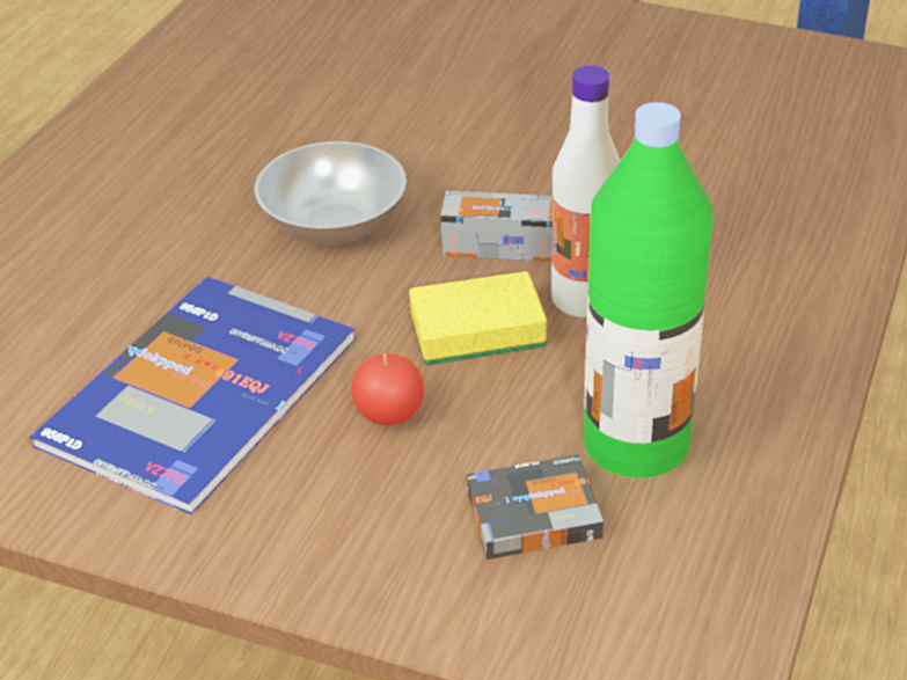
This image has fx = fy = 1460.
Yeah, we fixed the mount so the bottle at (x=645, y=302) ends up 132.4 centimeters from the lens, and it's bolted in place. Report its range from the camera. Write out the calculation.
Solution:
Distance = 132.4 cm (given)
So the depth is 132.4 cm.
